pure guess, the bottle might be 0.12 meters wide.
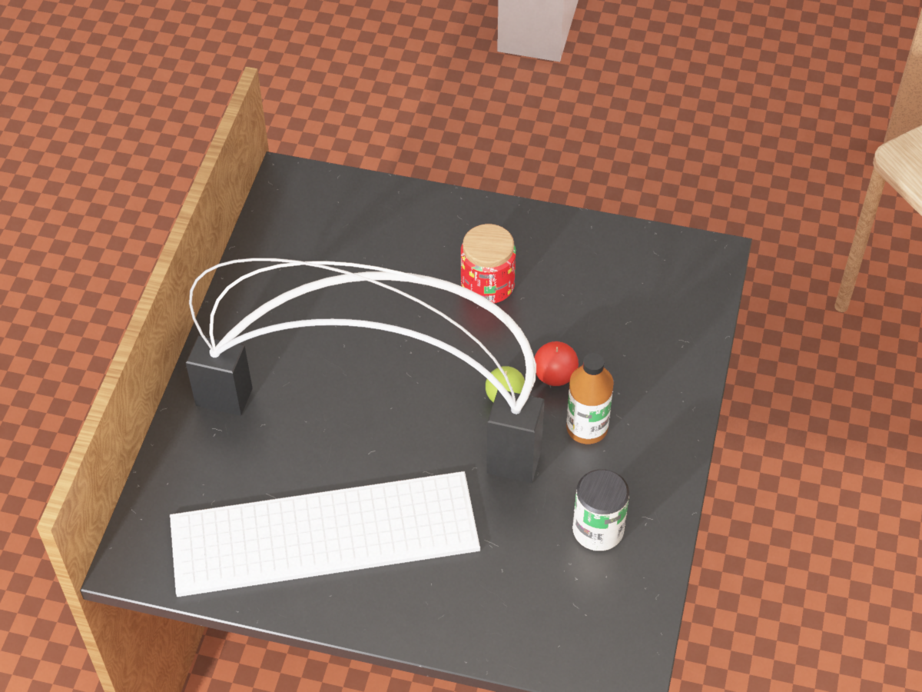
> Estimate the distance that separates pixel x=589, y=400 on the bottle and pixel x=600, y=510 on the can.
0.18 meters.
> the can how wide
0.07 meters.
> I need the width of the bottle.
0.06 meters.
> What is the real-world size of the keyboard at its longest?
0.43 meters.
